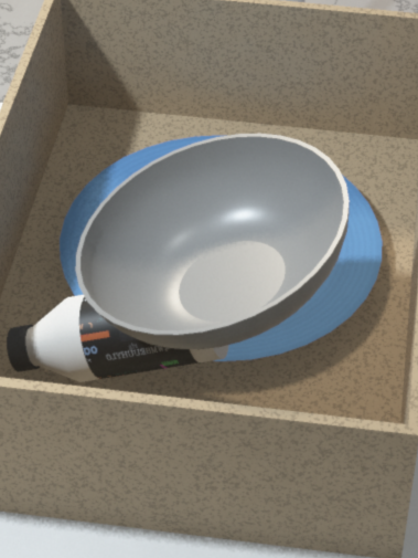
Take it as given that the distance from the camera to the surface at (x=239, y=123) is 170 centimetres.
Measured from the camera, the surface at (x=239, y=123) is 170 centimetres away.
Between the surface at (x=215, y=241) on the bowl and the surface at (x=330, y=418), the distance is 25.1 centimetres.
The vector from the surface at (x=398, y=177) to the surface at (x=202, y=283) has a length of 37.2 centimetres.
